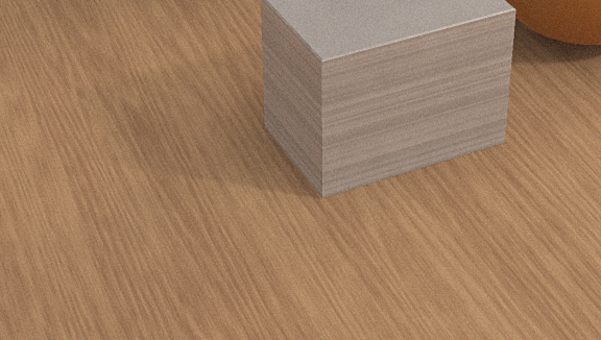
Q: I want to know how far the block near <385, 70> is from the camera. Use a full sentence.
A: The z-distance from the camera to the block near <385, 70> is 435mm.
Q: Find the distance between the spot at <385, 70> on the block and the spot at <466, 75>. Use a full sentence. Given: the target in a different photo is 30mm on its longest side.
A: As the crow flies, the spot at <385, 70> on the block to the spot at <466, 75> is 31mm.
